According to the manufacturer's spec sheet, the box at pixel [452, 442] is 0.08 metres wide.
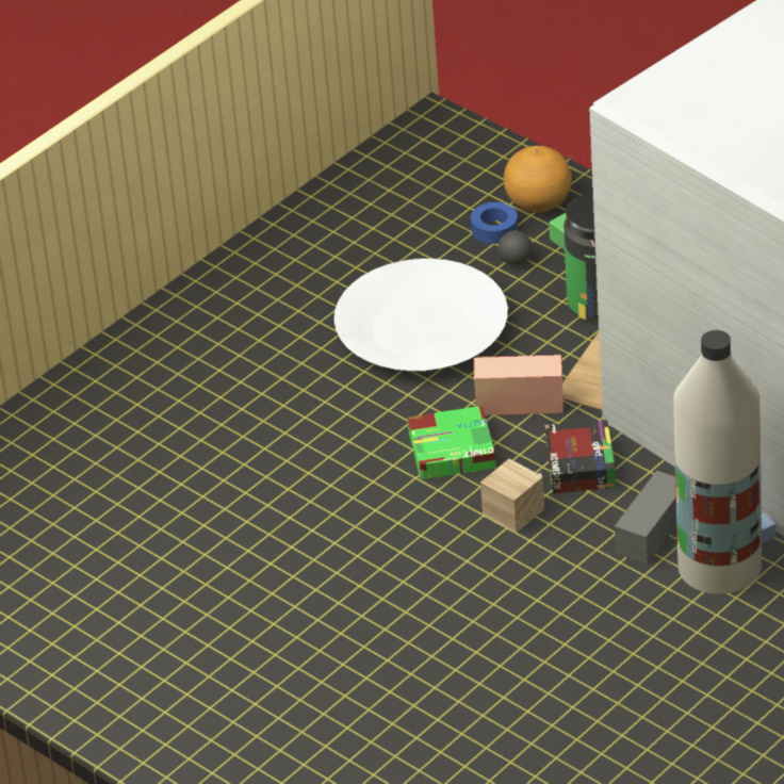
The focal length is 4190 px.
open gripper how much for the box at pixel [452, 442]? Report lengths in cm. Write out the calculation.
Physical span: about 8.0 cm (given)
There's nothing to calculate: the width is 8.0 cm.
